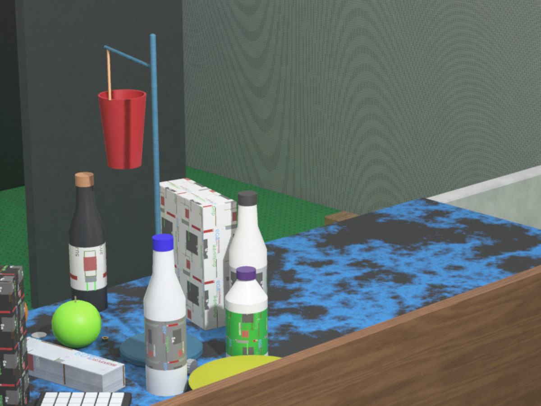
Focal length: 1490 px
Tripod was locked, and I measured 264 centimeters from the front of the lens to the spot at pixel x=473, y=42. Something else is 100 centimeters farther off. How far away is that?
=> 364 centimeters
